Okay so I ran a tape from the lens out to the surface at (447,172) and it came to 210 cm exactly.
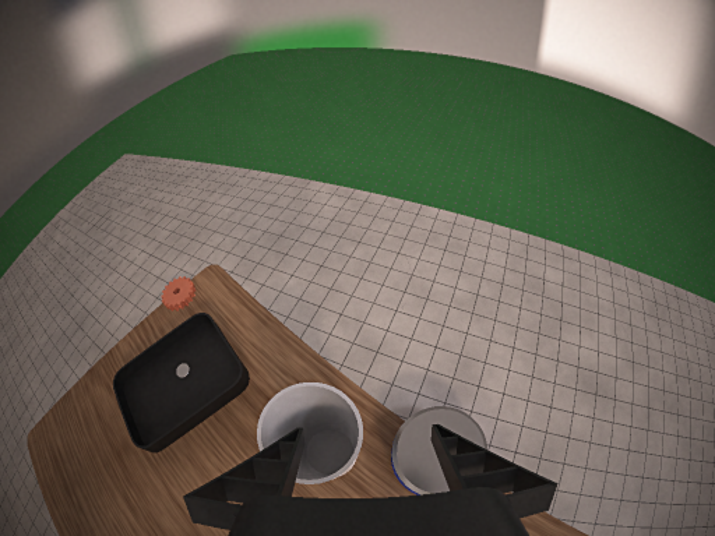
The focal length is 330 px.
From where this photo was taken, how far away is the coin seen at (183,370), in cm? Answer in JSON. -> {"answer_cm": 42.8}
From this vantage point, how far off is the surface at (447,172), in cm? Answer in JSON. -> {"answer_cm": 210}
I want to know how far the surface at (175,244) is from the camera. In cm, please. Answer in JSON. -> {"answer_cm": 62.1}
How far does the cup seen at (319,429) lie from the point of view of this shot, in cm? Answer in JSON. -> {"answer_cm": 36.4}
